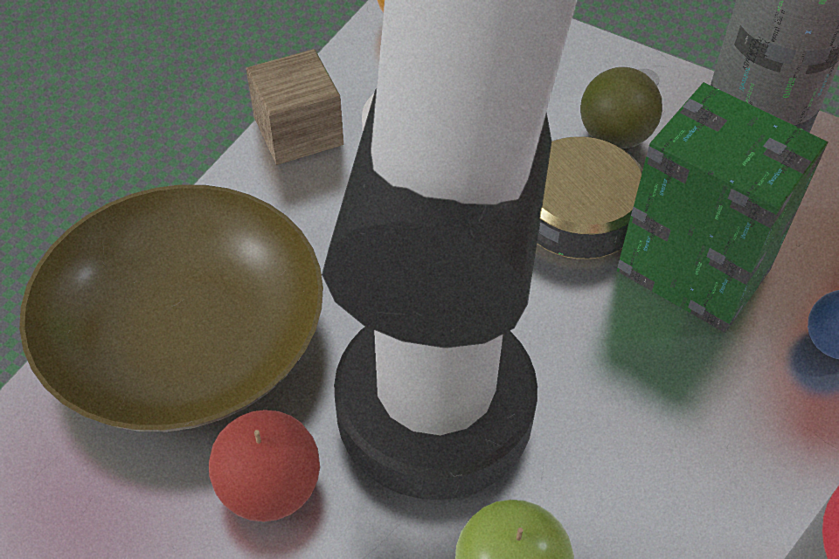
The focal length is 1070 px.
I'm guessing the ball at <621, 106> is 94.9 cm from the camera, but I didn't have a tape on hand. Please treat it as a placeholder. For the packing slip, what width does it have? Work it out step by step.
Distance from the camera ~ 73.4 cm
Opposite edges: (584, 91), (659, 120)
Size in pixels = sqrt((659 - 584)**2 + (120 - 91)**2) = 80 px
Physical size = distance from the camera * size in pixels / focal length = 73.4 * 80 / 1070 = 5.5 cm
